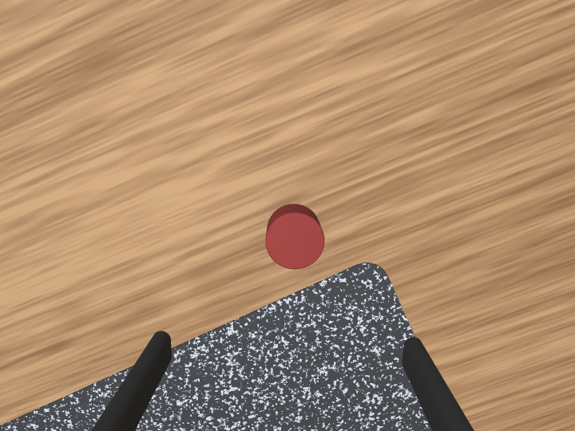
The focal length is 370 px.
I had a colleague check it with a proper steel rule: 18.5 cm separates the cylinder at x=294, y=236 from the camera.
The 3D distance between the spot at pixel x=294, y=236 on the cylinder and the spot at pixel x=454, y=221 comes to 9.4 cm.
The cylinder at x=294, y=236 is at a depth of 18.5 cm.
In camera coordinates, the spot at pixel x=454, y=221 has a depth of 20.9 cm.
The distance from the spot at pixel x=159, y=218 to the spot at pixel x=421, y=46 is 16.4 cm.
